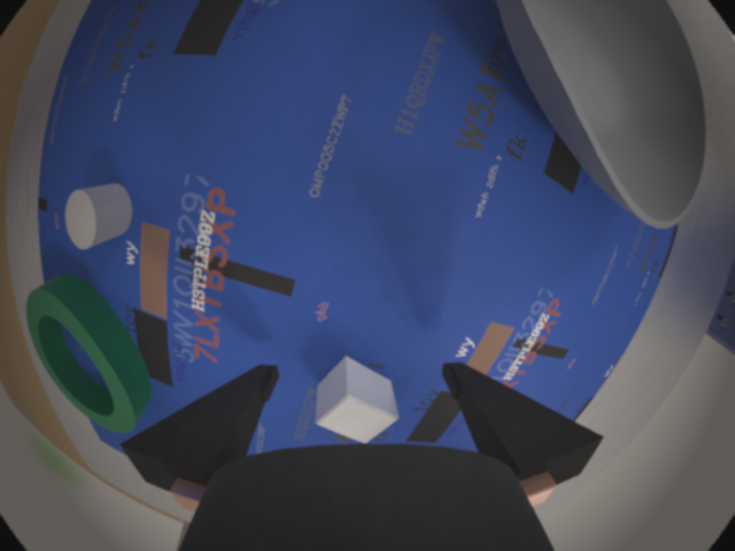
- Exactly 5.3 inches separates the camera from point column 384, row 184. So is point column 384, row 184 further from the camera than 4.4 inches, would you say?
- yes
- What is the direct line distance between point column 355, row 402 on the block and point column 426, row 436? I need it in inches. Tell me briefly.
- It comes to 4.8 inches.
